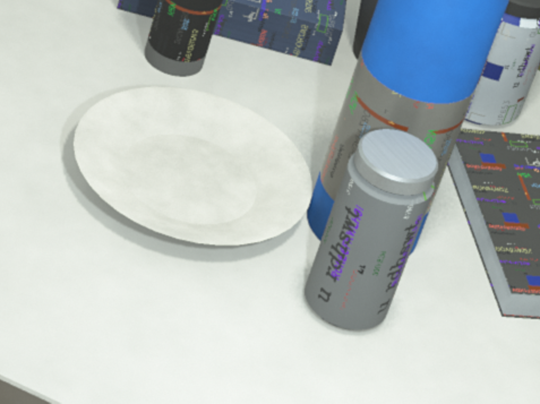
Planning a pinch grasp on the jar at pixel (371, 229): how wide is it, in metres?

0.06 m

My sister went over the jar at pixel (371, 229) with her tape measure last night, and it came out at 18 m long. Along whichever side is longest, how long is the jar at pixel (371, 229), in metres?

18 m can't be right. It looks like about 0.15 m.

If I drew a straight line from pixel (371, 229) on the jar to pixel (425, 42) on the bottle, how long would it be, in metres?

0.14 m

